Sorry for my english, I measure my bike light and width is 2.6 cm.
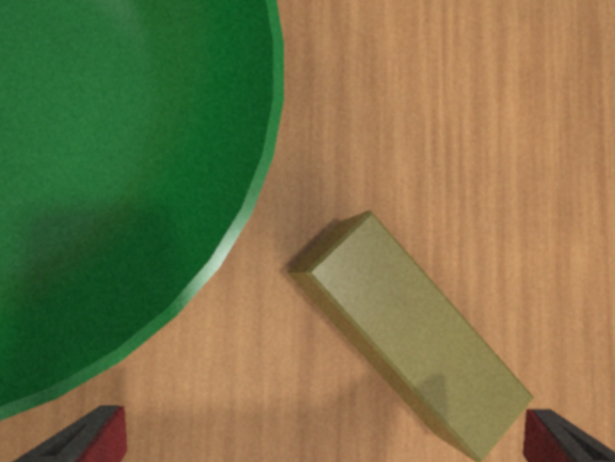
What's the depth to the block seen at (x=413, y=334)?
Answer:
15.3 cm.
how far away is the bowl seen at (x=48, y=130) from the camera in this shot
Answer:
16.2 cm.
